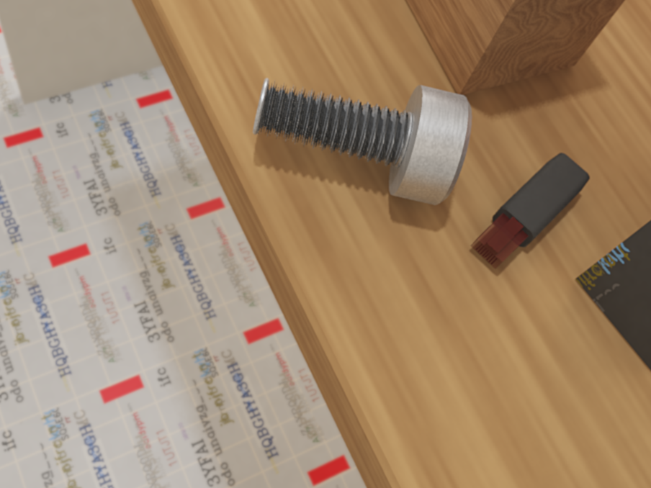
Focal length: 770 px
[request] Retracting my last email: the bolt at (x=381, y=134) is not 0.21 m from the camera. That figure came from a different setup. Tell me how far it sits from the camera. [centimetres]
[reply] 25.6 cm
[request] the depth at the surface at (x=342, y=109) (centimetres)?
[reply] 25.5 cm
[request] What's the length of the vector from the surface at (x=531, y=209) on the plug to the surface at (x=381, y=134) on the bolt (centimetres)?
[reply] 5.9 cm
